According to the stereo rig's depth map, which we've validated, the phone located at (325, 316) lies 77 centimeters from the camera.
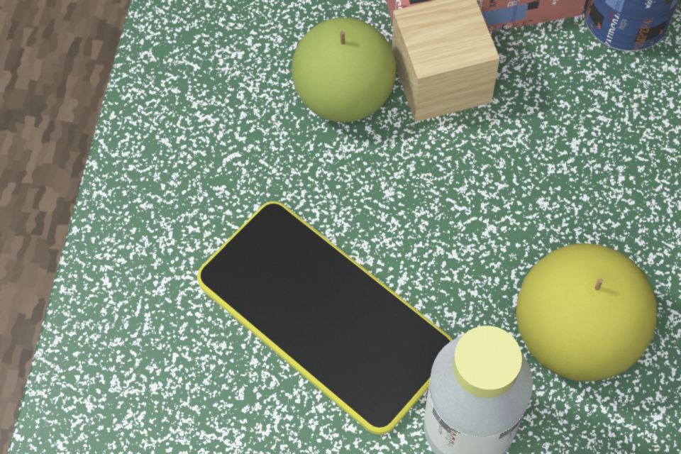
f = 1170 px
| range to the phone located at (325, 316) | 77 centimeters. |
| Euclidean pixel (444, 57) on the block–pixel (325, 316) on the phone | 19 centimeters. |
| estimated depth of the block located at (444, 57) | 80 centimeters. |
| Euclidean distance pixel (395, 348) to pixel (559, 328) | 11 centimeters. |
